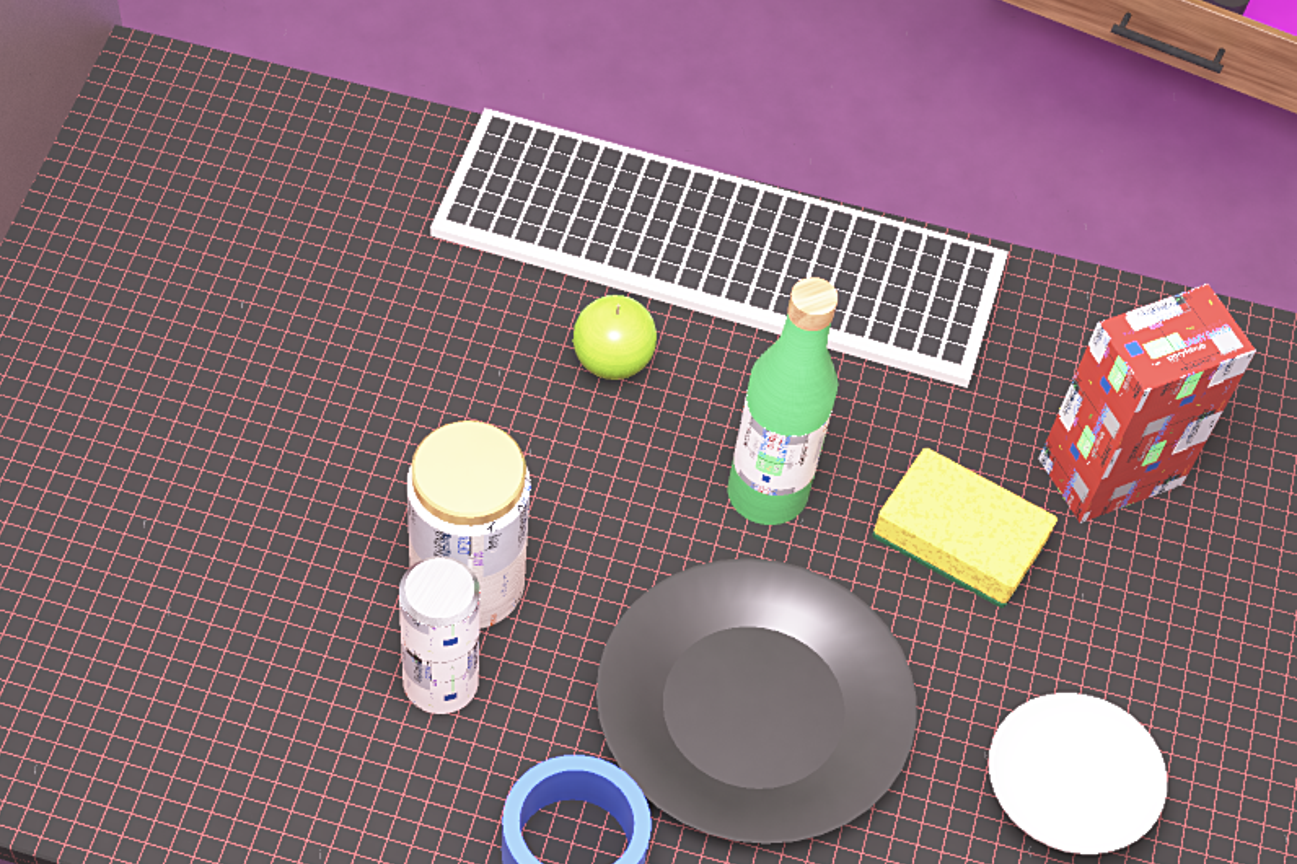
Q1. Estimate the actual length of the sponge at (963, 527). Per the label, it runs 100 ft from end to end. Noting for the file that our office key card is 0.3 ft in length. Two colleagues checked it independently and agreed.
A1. Roughly 0.4 ft. The 100 ft figure must have the wrong number or unit.

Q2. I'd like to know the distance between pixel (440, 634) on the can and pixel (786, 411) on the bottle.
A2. 0.9 ft

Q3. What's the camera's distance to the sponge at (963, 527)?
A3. 5.1 ft

